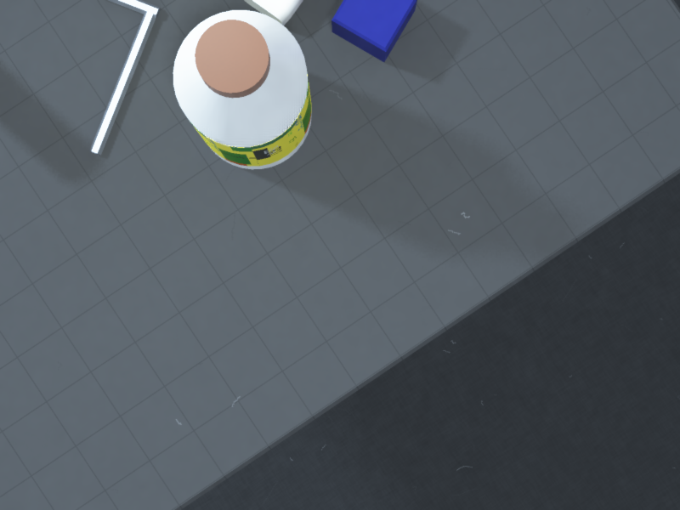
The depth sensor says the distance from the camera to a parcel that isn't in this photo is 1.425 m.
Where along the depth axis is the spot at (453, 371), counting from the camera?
1.447 m

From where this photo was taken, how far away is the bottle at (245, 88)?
0.576 m

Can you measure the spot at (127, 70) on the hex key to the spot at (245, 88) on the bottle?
0.169 m

